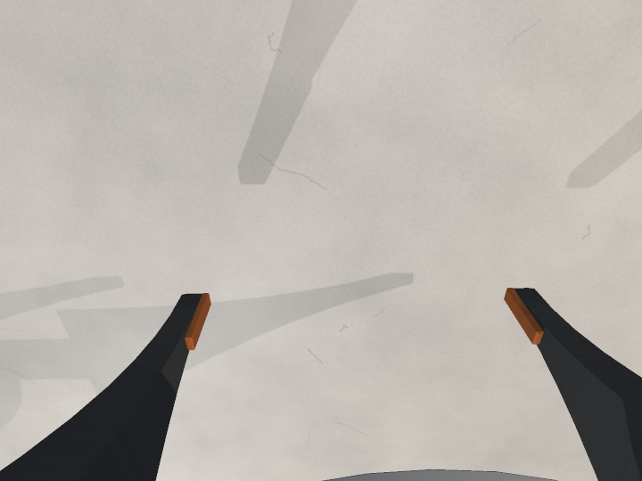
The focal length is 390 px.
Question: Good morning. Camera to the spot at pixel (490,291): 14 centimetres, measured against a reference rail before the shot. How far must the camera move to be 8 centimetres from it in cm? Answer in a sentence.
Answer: It works out to 6 centimetres.

